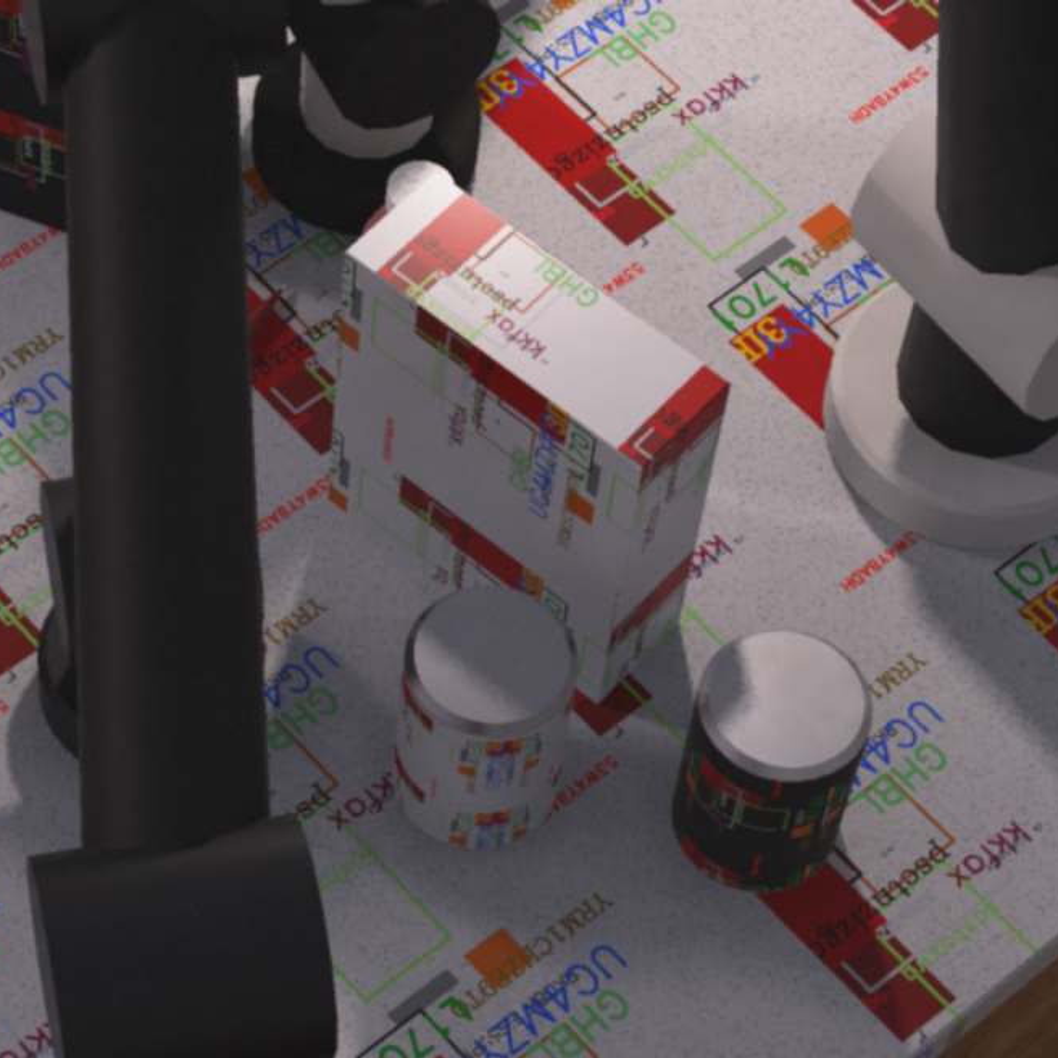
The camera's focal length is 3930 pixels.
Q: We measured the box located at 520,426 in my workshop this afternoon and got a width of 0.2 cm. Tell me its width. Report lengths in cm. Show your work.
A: 0.2 cm can't be right, so I'll go by the picture.
Depth: about 171.2 cm
Edge pixels: (342, 299), (691, 564)
Size in pixels = sqrt((691 - 342)^2 + (564 - 299)^2) = 438 px
Actual size = depth * size in pixels / focal length = 171.2 * 438 / 3930 = 19.1 cm
